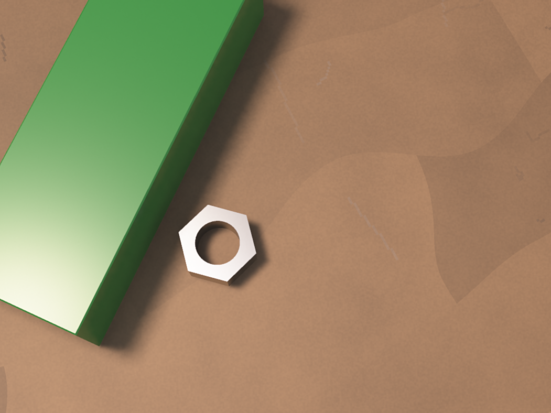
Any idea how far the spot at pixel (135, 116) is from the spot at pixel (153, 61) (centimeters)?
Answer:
Approximately 1.6 centimeters.
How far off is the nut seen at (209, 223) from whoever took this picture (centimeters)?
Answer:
Approximately 28.7 centimeters.
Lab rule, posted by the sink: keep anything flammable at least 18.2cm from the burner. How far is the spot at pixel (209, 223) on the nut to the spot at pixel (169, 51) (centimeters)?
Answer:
Approximately 4.9 centimeters.
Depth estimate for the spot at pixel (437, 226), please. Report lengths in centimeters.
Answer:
Approximately 29.5 centimeters.
